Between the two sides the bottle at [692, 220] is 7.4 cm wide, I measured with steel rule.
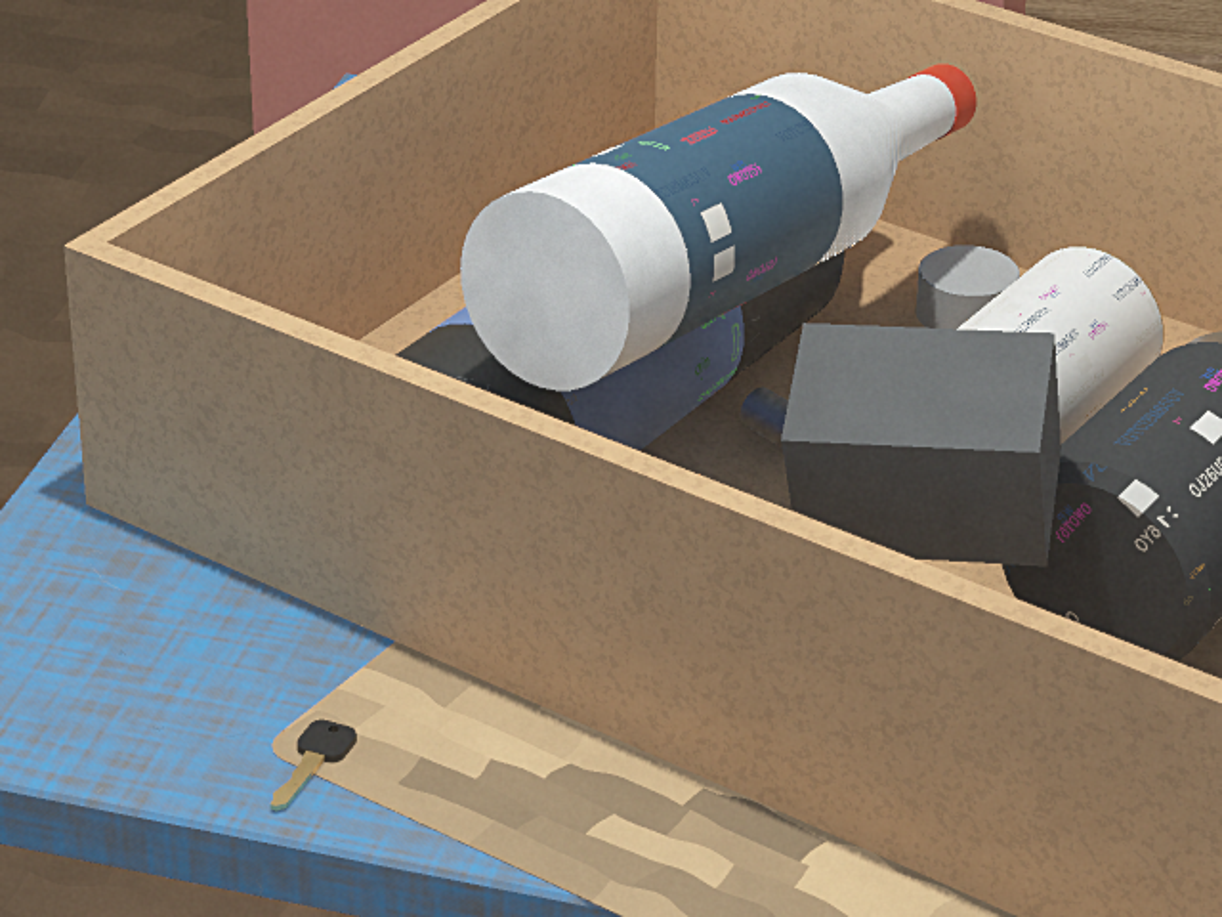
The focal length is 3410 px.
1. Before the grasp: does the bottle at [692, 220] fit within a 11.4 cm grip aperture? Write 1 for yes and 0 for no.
1
